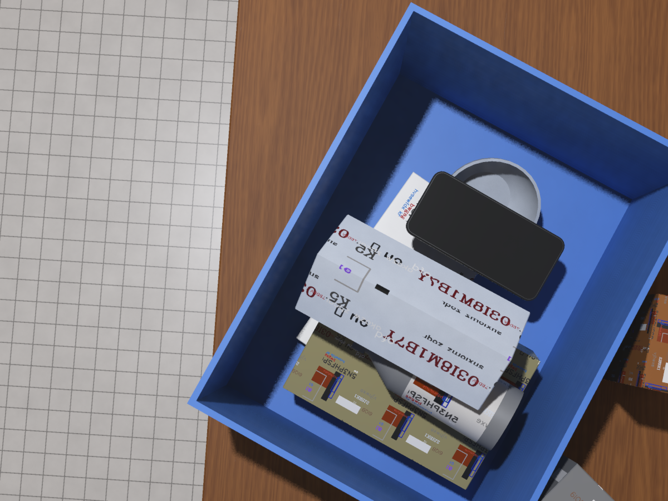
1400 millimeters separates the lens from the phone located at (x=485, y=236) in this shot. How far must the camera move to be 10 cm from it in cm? 130
